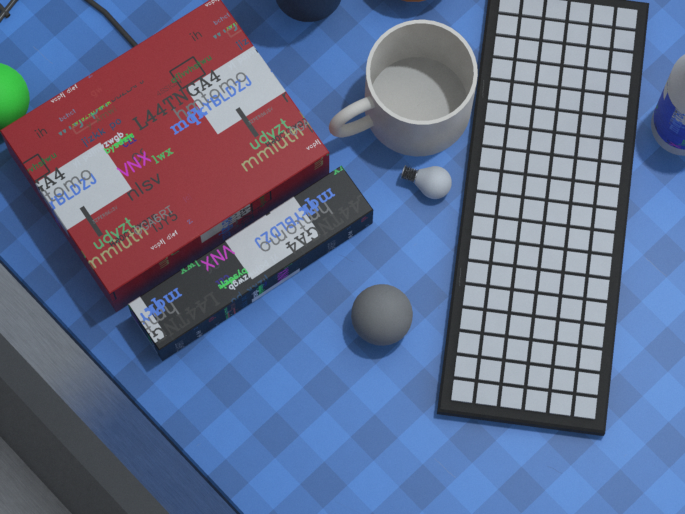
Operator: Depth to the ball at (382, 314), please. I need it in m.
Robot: 1.69
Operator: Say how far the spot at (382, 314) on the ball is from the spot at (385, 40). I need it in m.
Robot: 0.22
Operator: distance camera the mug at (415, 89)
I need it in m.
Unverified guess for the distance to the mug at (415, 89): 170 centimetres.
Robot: 1.78
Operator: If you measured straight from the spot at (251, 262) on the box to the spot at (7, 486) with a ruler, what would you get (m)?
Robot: 0.94
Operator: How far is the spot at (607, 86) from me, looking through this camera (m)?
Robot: 1.77
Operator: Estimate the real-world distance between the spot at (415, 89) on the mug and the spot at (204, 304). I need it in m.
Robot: 0.25
